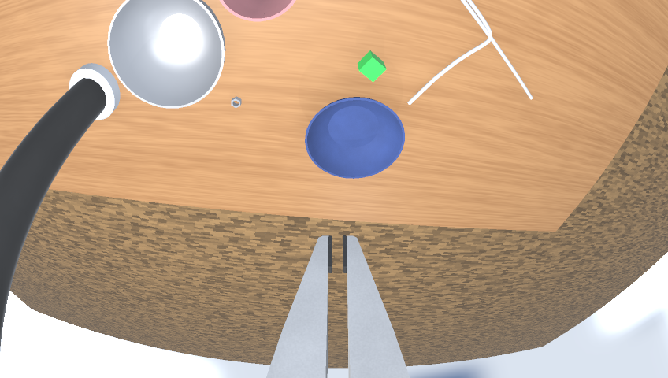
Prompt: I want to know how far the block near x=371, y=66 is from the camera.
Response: 35.6 centimetres

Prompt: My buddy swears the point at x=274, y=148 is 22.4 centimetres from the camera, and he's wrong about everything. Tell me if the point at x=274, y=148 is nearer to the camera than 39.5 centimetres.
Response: no

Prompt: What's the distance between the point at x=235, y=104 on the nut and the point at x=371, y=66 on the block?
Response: 18.9 centimetres

